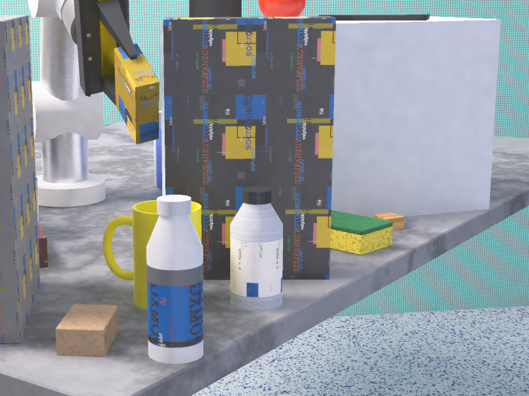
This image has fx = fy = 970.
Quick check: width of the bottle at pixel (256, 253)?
roughly 5.3 centimeters

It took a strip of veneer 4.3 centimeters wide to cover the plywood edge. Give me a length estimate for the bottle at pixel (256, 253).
roughly 12.8 centimeters

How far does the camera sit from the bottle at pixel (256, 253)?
roughly 98.8 centimeters

